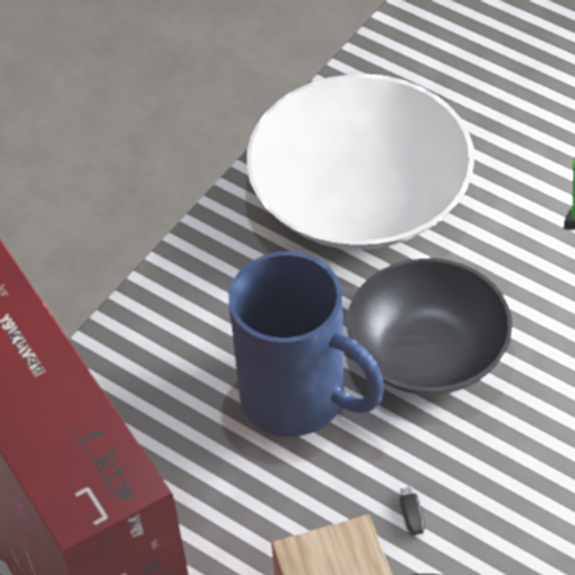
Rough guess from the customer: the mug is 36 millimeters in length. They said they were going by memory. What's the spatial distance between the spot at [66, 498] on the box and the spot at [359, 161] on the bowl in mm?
556

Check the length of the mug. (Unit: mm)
122

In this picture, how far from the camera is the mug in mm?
1029

